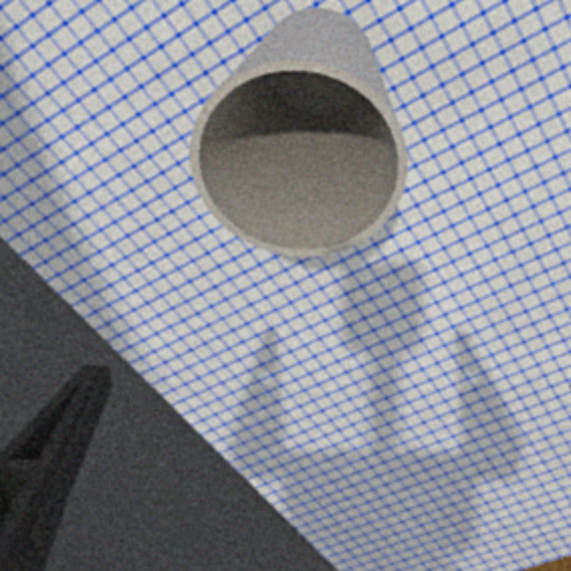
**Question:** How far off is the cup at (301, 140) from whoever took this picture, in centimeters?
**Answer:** 29.6 centimetres

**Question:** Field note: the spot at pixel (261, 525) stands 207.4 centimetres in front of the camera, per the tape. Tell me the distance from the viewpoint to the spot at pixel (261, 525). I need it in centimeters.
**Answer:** 207.4 centimetres

